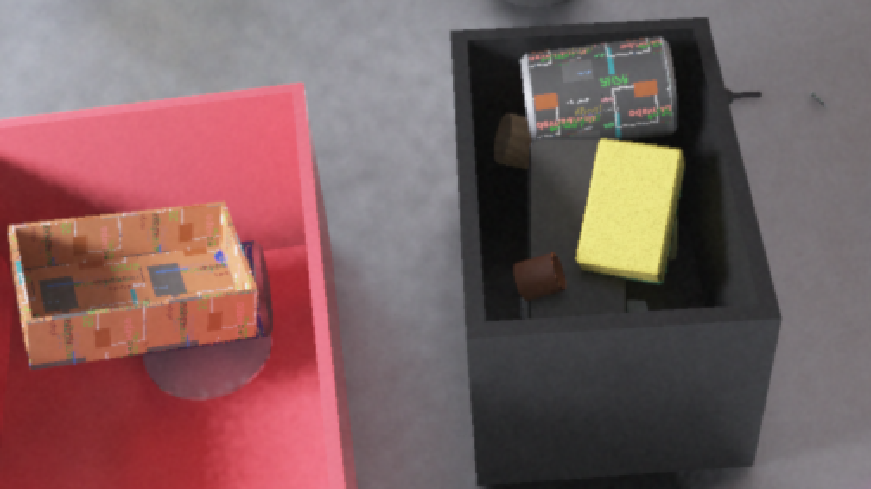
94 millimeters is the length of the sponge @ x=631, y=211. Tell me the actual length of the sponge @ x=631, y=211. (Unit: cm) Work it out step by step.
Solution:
Physical span ≈ 9.4 cm (given)
So the length is 9.4 cm.
